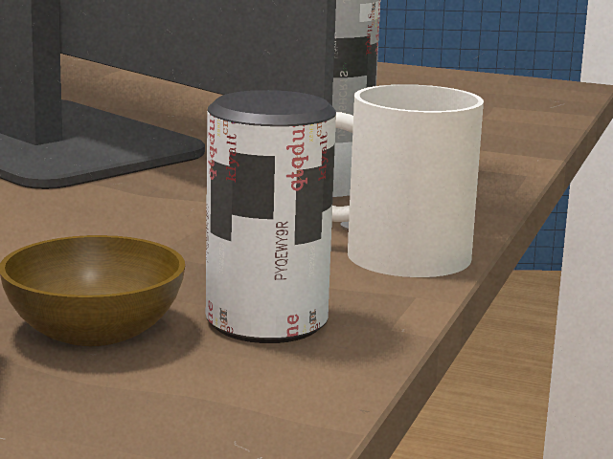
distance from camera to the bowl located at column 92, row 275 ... 71.5 centimetres
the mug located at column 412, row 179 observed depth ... 76.1 centimetres
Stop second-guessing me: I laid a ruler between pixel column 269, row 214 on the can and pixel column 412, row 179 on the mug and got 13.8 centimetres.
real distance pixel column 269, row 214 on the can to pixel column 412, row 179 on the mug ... 13.8 centimetres
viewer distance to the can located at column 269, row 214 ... 64.9 centimetres
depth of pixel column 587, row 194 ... 201.7 centimetres
